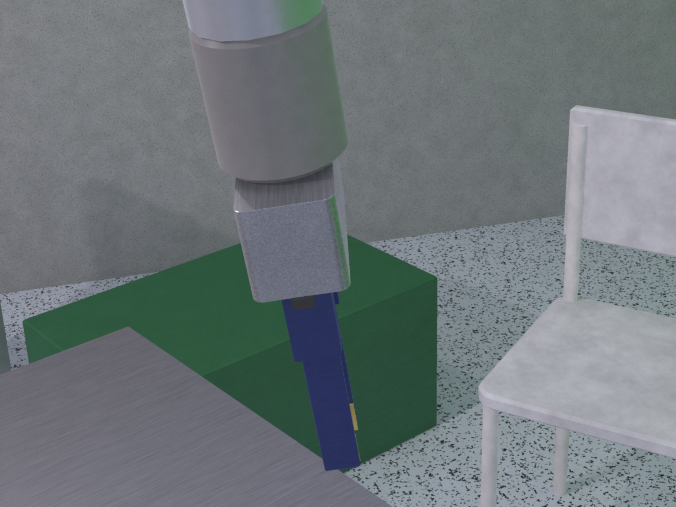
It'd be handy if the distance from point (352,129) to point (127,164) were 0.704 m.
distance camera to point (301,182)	0.531 m
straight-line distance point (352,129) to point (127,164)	0.651 m
